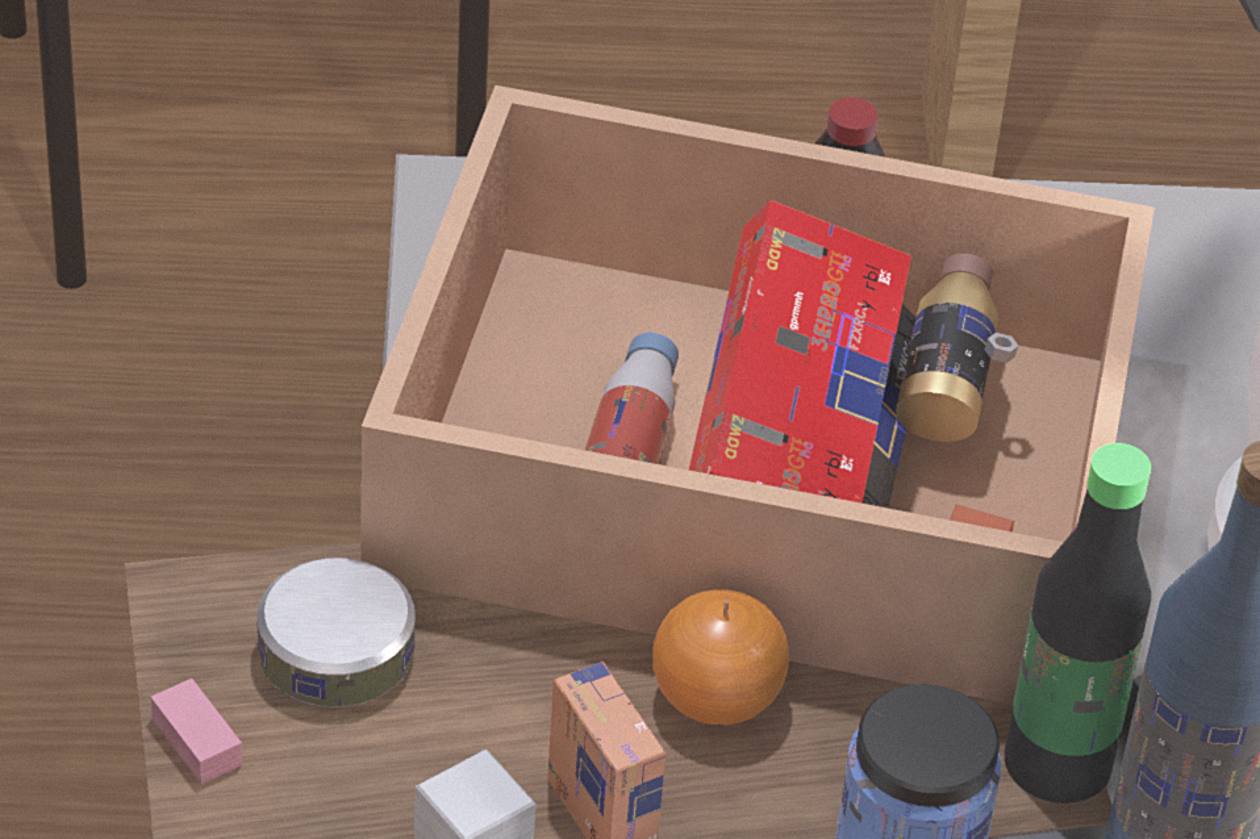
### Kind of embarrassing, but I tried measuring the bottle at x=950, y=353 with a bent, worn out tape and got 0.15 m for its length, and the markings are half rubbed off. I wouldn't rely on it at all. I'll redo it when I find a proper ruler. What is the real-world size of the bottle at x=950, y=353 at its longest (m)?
0.12 m.

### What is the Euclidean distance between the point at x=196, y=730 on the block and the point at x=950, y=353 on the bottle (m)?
0.48 m.

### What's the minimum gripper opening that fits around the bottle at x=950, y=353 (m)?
0.05 m.

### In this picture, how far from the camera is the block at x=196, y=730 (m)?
1.89 m.

